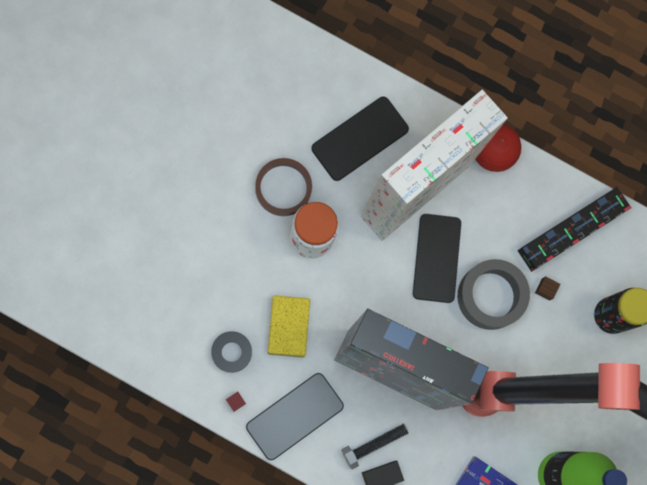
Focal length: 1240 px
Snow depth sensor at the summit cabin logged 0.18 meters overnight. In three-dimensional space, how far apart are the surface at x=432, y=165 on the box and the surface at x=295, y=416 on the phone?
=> Estimated: 0.49 meters.
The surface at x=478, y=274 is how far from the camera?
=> The camera is 1.99 meters from the surface at x=478, y=274.
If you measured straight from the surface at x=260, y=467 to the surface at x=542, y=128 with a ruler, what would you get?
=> Roughly 0.96 meters.
